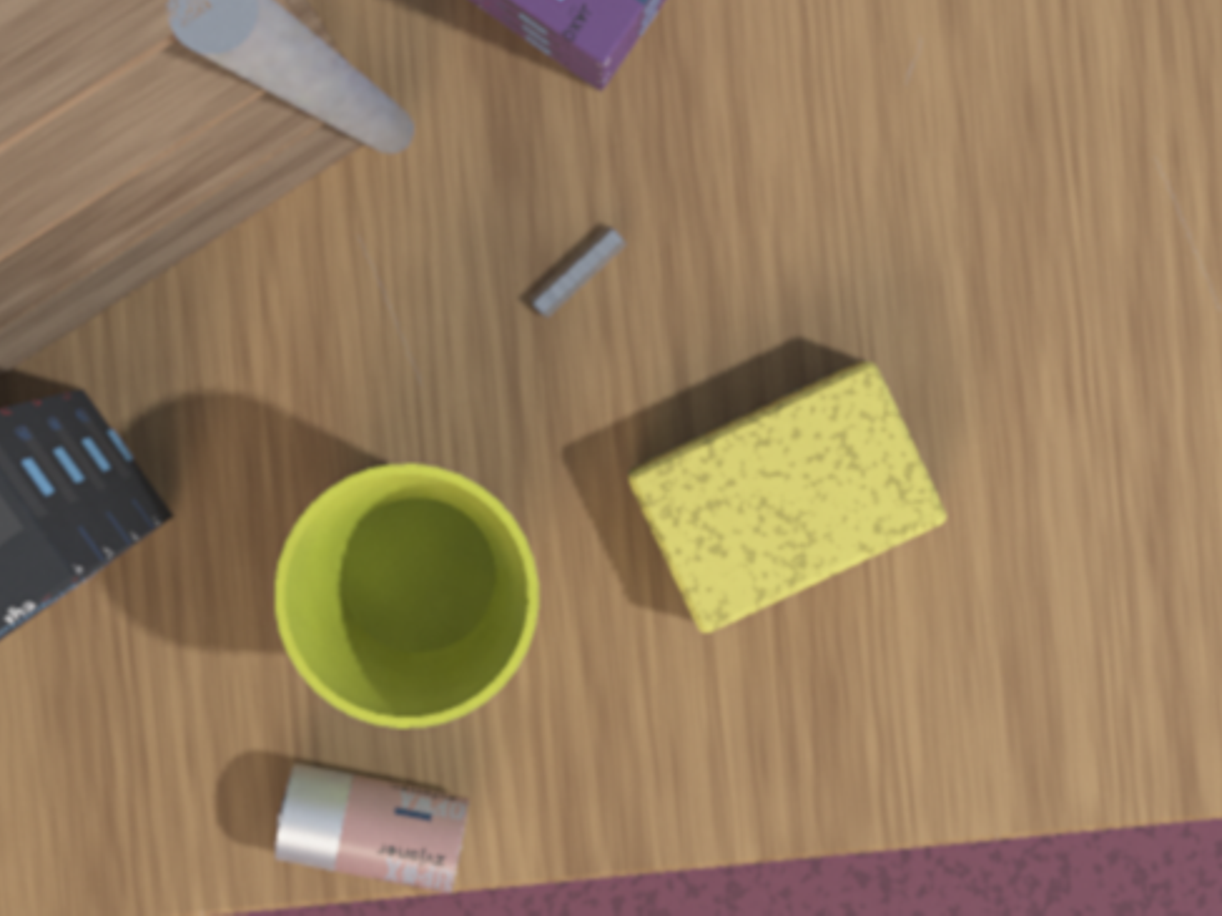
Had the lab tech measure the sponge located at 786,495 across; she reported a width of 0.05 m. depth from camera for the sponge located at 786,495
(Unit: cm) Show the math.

Actual size = 5.0 cm (given)
Edges: (748, 413), (825, 576)
Size in the image = sqrt((825 - 748)^2 + (576 - 413)^2) = 180 px
Focal length ≈ 3970 px
Distance = focal length * actual size / size in the image = 3970 * 5.0 / 180 = 110.3 cm
